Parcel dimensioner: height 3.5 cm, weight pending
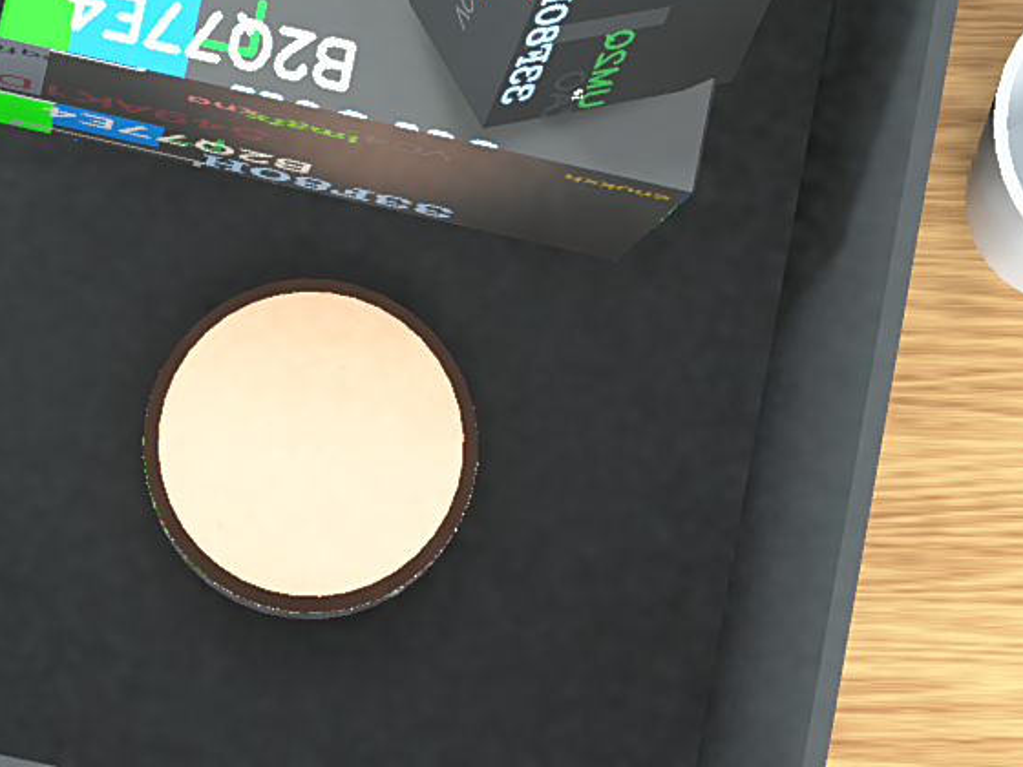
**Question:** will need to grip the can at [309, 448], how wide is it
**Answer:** around 8.4 cm

